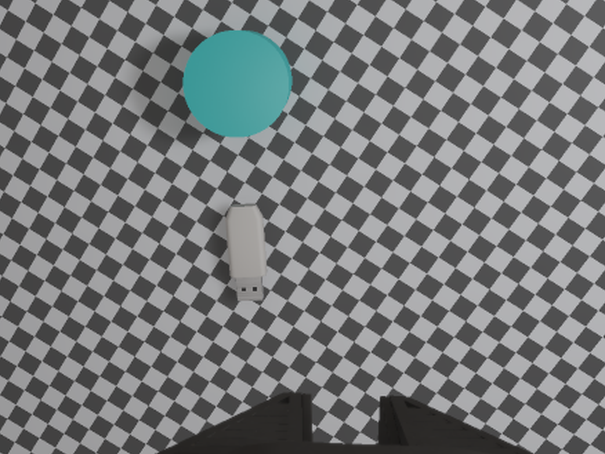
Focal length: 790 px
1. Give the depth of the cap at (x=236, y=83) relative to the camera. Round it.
Around 32 cm.
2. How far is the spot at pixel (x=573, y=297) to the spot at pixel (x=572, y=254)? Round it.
Around 2 cm.
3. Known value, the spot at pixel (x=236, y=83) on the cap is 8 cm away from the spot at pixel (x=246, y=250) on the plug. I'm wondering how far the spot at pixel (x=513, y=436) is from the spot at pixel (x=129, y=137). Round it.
Around 23 cm.
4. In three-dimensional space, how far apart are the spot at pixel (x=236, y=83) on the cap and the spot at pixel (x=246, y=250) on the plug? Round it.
8 cm.
